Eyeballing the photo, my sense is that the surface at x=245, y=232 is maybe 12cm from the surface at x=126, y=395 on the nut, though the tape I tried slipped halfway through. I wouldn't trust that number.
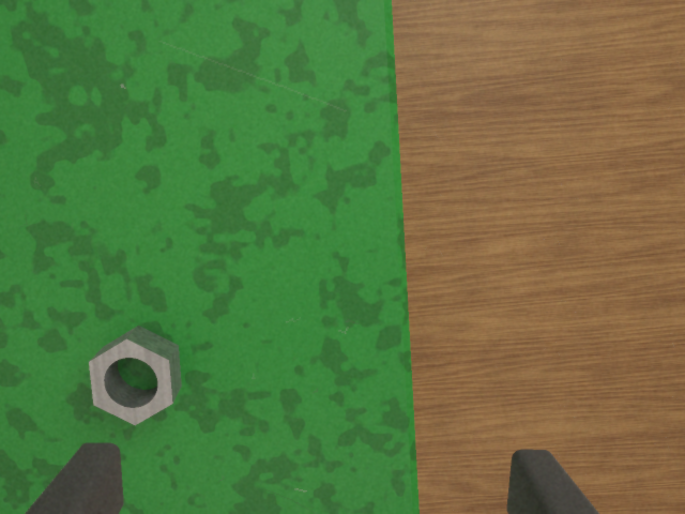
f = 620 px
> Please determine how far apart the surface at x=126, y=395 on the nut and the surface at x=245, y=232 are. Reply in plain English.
5.1cm or so.
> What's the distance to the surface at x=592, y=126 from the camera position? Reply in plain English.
Close to 81cm.
